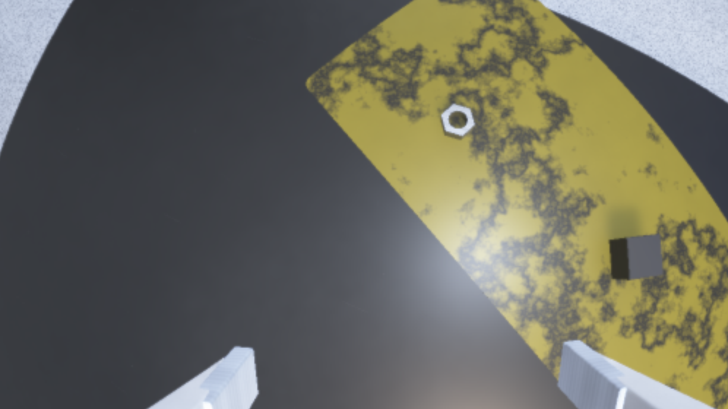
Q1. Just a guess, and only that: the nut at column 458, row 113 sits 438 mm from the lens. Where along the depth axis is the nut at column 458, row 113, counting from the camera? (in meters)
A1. 0.342

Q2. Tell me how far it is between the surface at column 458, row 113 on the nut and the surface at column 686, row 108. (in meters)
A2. 0.253

